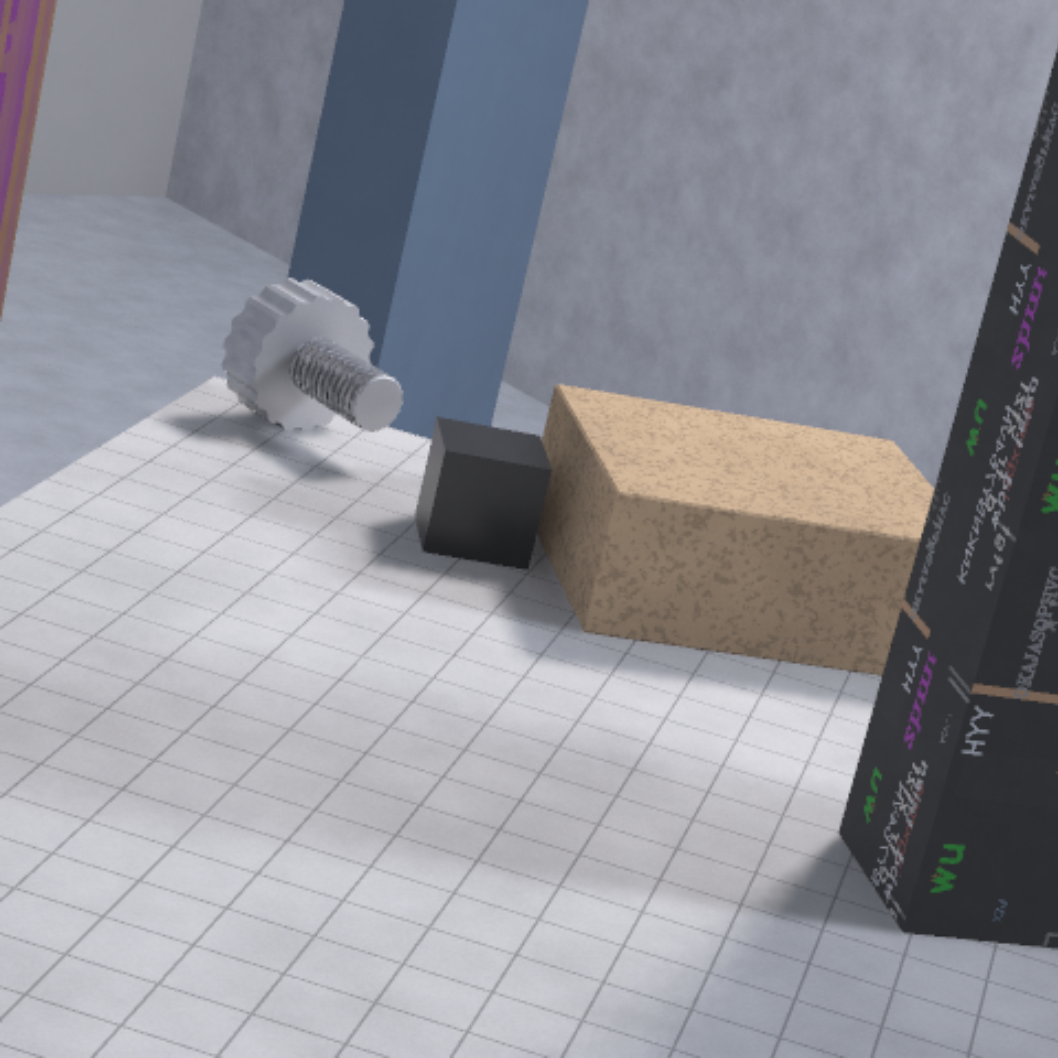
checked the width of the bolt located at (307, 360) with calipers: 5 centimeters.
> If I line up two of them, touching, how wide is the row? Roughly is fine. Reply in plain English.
It works out to 10 centimeters.
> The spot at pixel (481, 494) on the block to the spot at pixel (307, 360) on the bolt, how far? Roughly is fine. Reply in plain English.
It comes to 11 centimeters.
